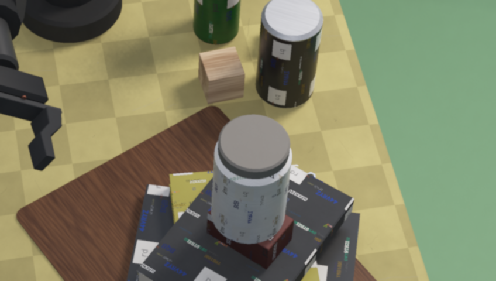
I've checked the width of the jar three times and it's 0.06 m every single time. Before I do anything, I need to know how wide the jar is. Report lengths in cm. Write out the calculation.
Actual size ≈ 6.0 cm (from the question)
Answer: 6.0 cm
